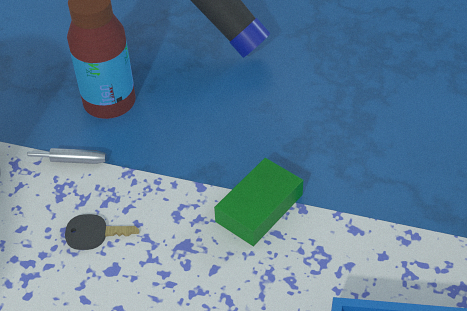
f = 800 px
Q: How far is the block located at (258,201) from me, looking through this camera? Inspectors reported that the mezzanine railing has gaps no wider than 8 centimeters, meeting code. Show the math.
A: Real span: about 5.9 cm
Edge pixels: (229, 231), (287, 170)
Span in pixels = sqrt((287 - 229)^2 + (231 - 170)^2) = 84 px
Distance = focal length * real span / span in pixels = 800 * 5.9 / 84 = 56.2 cm
